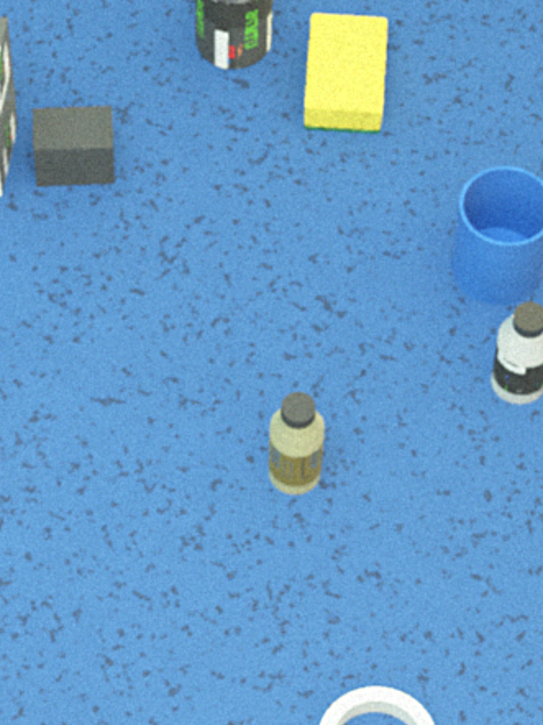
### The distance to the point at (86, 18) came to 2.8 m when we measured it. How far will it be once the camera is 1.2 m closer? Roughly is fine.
1.6 m

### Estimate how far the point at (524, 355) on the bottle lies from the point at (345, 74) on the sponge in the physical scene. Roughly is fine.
~0.4 m

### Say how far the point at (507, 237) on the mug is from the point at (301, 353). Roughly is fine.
~0.2 m

